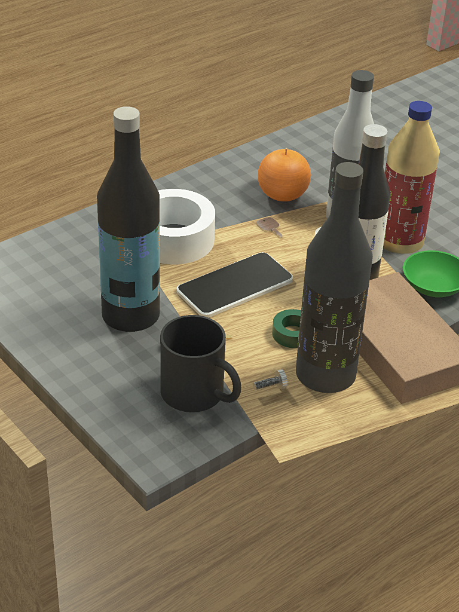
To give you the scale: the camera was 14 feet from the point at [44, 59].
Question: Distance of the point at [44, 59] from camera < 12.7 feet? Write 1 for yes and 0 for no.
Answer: 0

